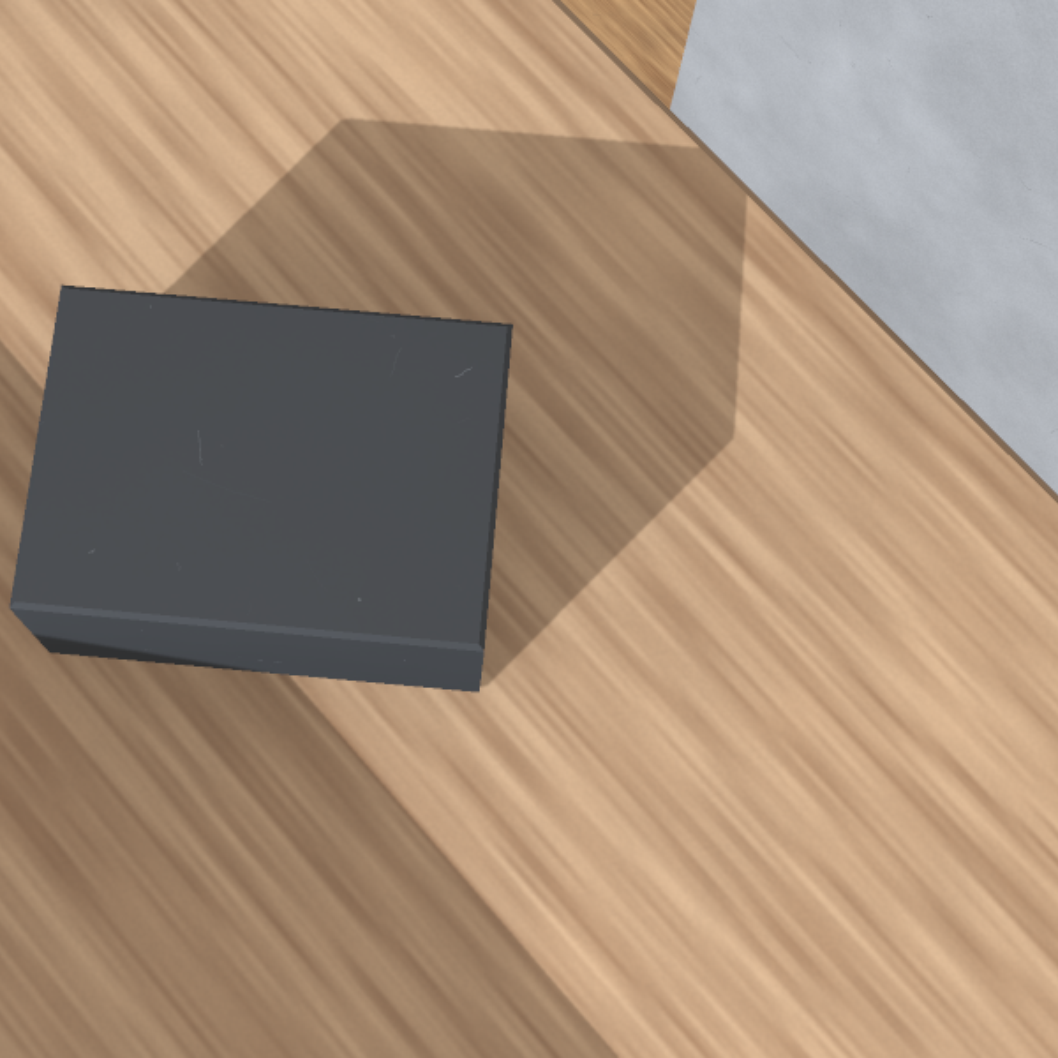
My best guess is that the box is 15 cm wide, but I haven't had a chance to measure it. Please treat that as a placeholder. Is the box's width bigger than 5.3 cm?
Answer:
Yes
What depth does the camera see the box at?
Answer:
25.6 cm
